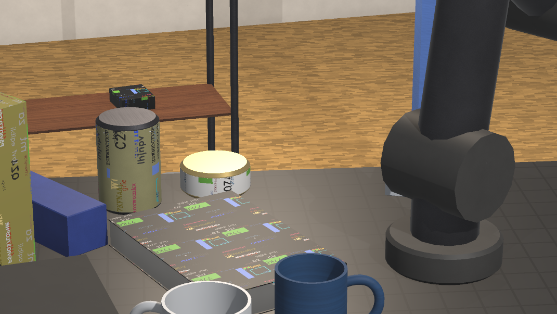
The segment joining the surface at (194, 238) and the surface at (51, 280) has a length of 28cm.
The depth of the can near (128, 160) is 175cm.
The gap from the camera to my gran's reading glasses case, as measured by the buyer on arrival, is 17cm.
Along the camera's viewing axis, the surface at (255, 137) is 395cm out.
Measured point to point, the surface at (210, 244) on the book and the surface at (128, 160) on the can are 18cm apart.
